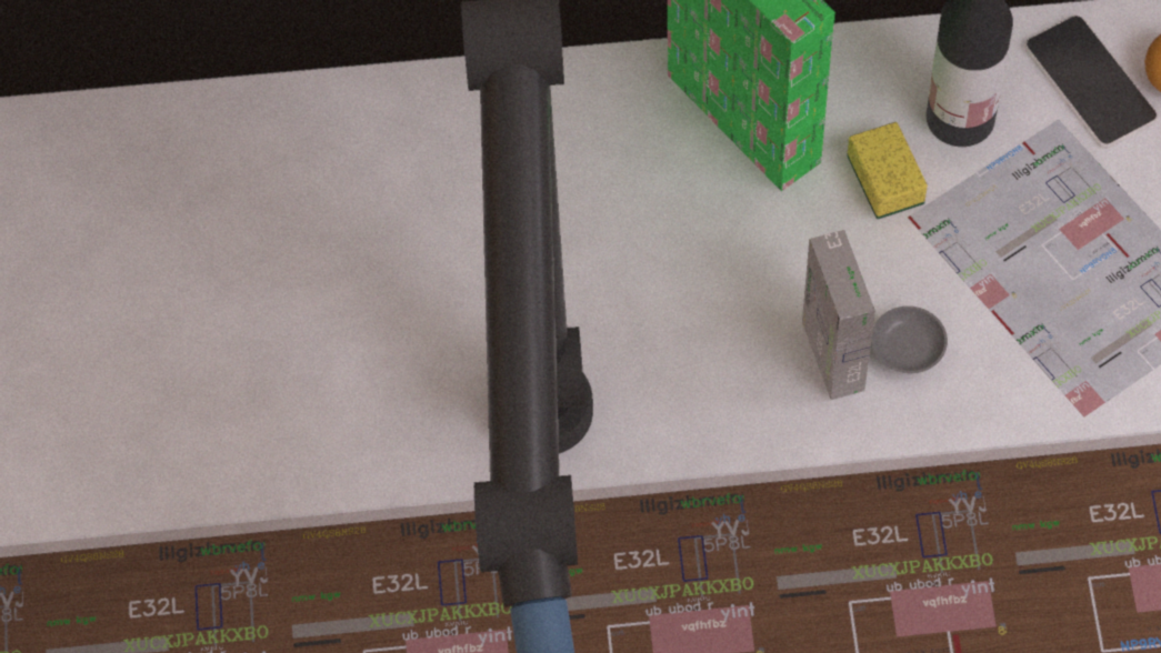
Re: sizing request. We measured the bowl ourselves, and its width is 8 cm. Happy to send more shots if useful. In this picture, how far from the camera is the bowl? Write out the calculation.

True size = 8.0 cm (your figure)
Edges: (872, 339), (947, 339)
Apparent size = 947 - 872 = 75 px
Focal length ≈ 2990 px
Depth = focal length × true size / apparent size = 2990 × 8.0 / 75 = 318.9 cm
